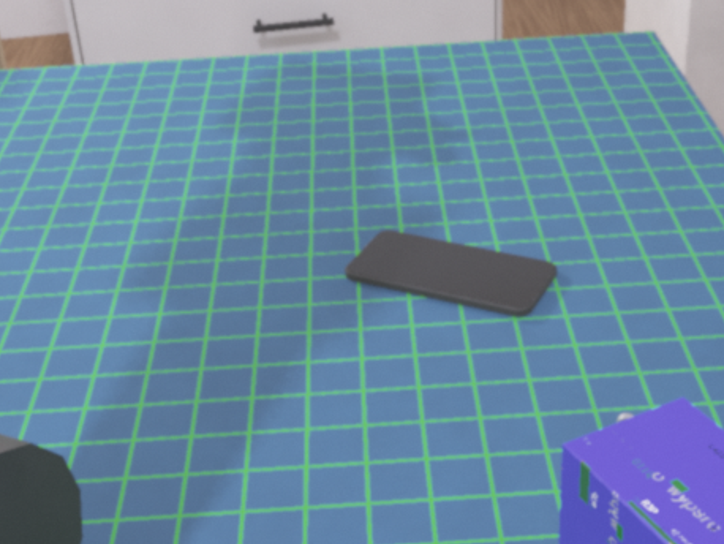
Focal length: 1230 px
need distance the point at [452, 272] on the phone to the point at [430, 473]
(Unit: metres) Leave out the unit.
0.22
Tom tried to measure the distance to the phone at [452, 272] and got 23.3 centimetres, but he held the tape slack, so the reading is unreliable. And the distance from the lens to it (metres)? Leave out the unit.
0.923
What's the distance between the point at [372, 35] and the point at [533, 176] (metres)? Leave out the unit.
0.802
